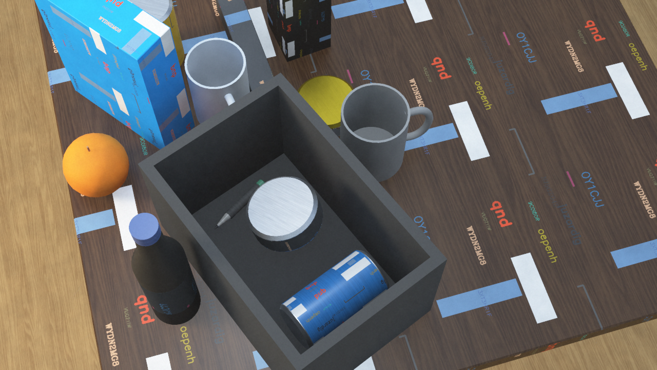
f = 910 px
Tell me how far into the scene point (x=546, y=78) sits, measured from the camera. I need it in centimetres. 127.7 centimeters.
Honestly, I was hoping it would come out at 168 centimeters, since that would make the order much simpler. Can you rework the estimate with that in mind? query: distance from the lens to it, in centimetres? 127.7 centimeters.
